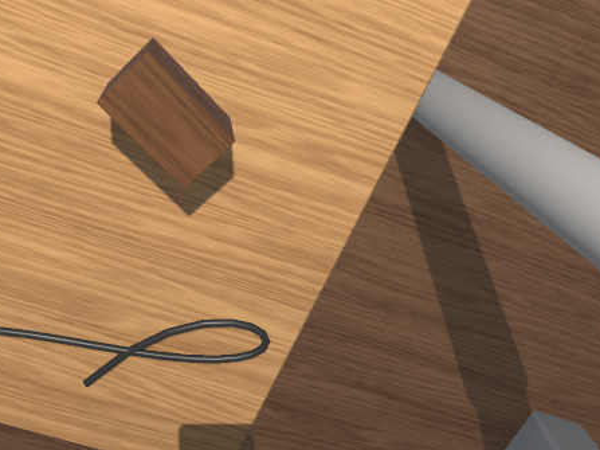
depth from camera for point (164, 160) 360 millimeters
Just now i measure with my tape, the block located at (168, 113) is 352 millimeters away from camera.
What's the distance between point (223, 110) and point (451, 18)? 153 millimeters
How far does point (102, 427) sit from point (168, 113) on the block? 293 millimeters
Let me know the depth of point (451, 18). 412 millimeters
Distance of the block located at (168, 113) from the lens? 352 millimeters
